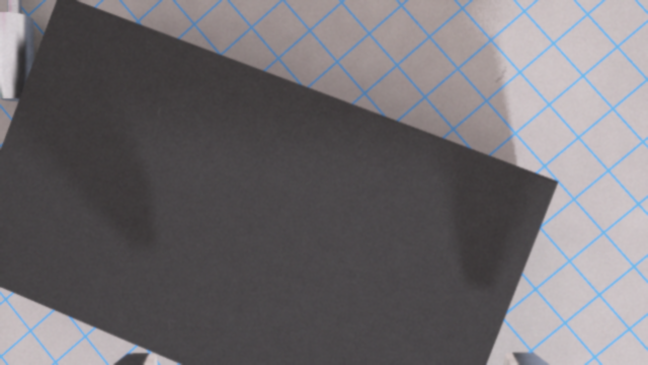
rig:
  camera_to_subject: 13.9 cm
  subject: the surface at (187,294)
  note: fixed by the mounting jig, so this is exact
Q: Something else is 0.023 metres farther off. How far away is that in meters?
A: 0.162 metres
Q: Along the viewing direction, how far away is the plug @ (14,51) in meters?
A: 0.17 metres
